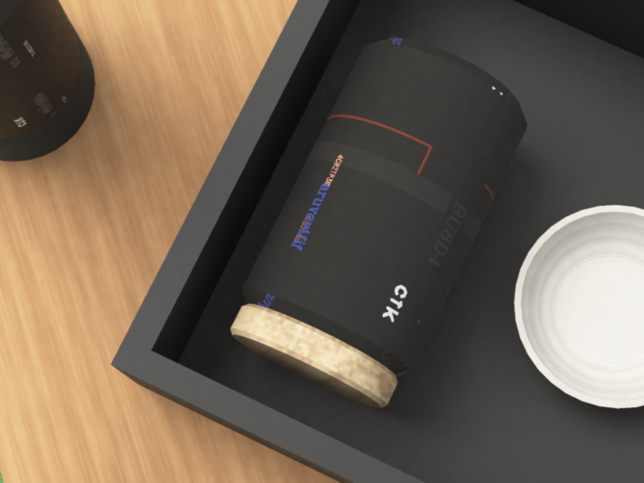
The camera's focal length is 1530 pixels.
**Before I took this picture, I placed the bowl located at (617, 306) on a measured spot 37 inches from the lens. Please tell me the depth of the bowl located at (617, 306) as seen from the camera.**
37 inches

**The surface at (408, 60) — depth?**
about 34.3 inches

